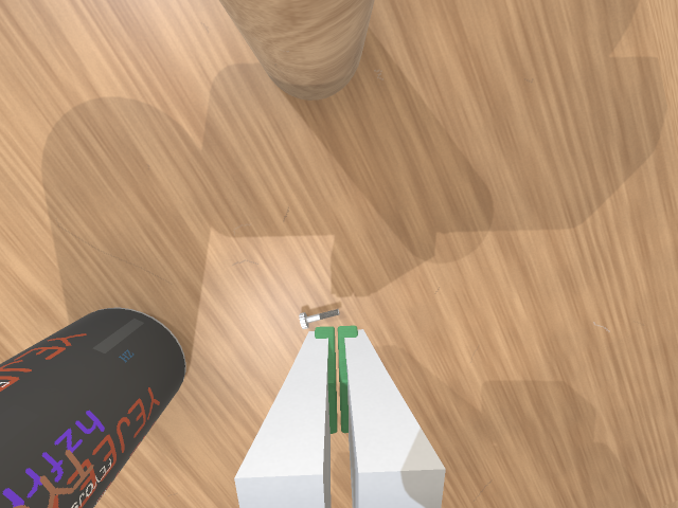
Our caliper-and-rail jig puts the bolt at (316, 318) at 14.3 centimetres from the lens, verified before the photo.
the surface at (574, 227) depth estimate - 13.9 centimetres
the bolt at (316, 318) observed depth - 14.3 centimetres
